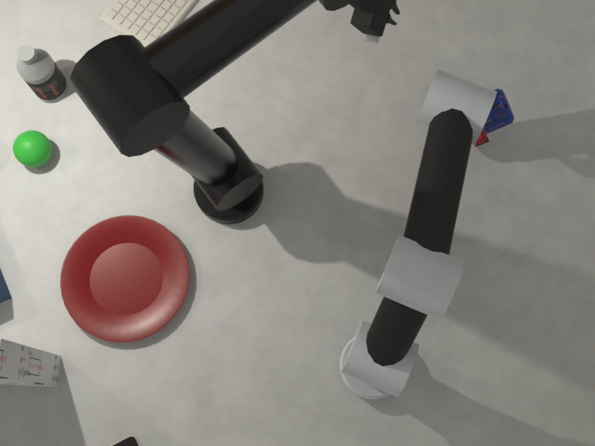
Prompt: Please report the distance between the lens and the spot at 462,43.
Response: 154.8 cm

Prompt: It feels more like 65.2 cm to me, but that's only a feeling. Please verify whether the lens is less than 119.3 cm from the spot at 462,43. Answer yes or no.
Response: no

